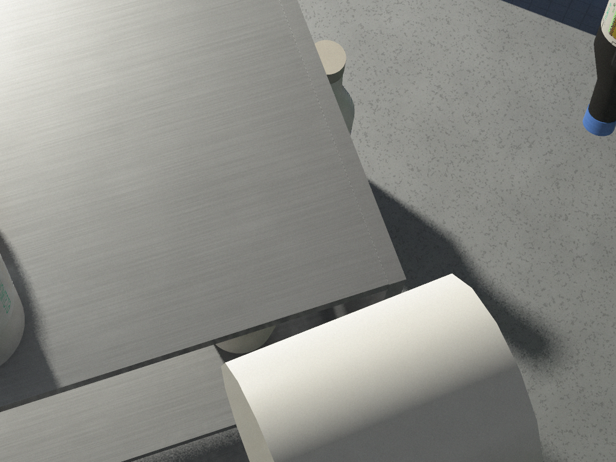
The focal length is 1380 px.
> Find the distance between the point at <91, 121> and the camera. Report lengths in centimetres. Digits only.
78.5
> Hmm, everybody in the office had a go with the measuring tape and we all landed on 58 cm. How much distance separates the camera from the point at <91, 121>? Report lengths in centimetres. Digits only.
58
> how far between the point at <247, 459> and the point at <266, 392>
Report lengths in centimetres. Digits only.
49.4
